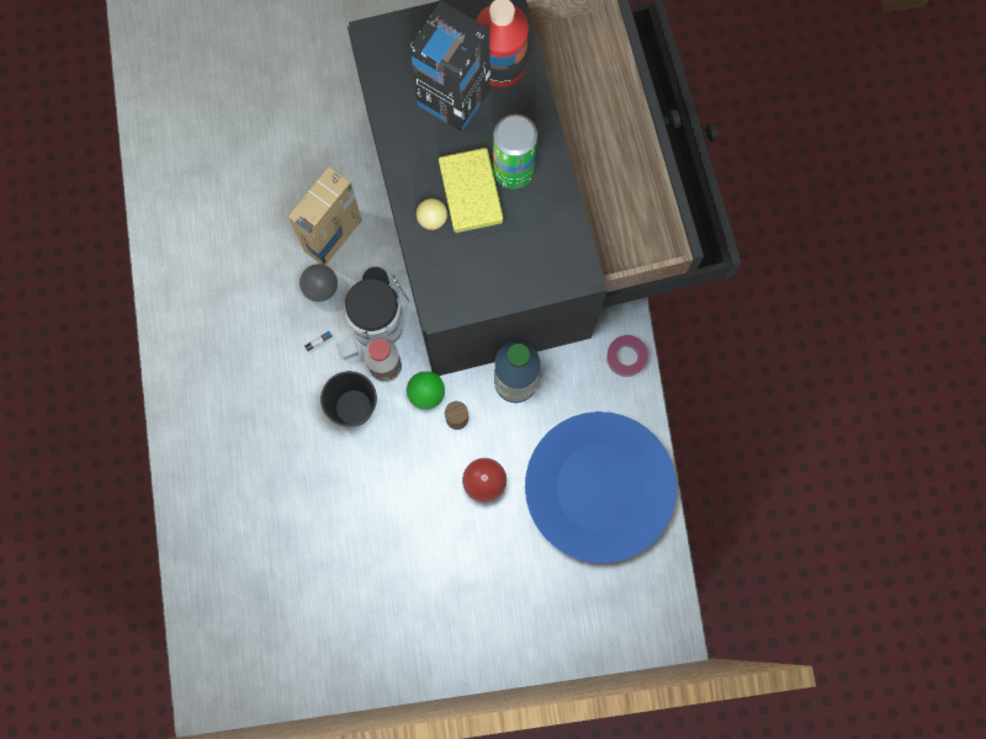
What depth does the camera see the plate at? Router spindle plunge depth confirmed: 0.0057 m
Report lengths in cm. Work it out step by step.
Physical size ≈ 21.8 cm
Endpoints: (525, 487), (676, 487)
Size in the image = 676 - 525 = 151 px
Focal length ≈ 1370 px
Distance = focal length · physical size / size in the image = 1370 · 21.8 / 151 = 197.8 cm
